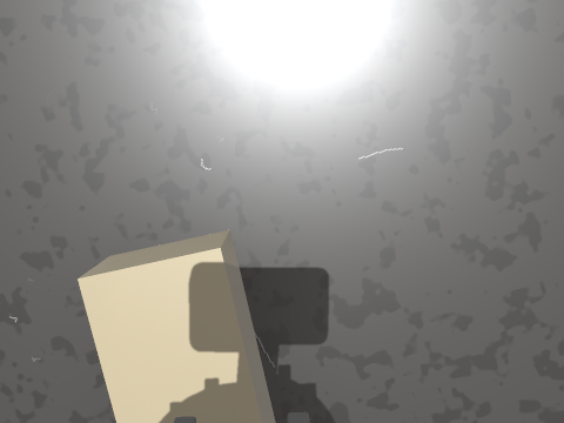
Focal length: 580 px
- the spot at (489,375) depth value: 256 millimetres
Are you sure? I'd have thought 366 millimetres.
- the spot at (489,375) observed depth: 256 millimetres
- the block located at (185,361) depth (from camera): 214 millimetres
